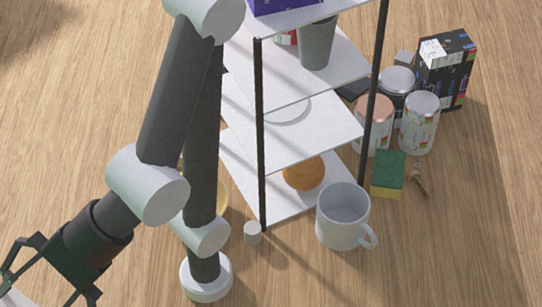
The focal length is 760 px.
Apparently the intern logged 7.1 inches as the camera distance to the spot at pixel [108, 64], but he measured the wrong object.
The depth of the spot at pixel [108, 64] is 105.5 inches.
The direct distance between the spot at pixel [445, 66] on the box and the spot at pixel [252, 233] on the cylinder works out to 18.9 inches.
